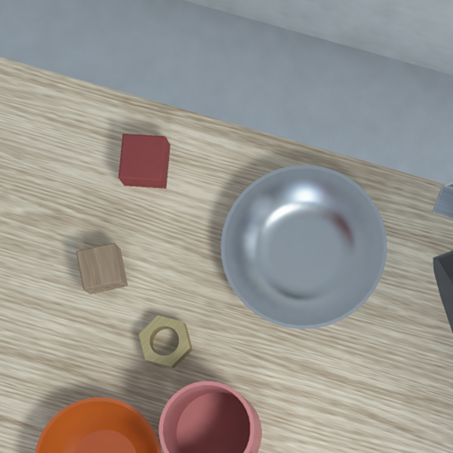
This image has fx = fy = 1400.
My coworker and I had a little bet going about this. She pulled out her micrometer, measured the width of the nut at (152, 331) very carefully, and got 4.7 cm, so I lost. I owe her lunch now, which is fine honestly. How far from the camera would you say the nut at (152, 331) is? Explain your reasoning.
Actual size ≈ 4.7 cm (your figure)
Edge pixels: (147, 360), (184, 323)
Apparent size = √((184 − 147)² + (360 − 323)²) = 52 px
Depth = focal length × actual size ÷ apparent size = 1400 × 4.7 ÷ 52 = 126.5 cm
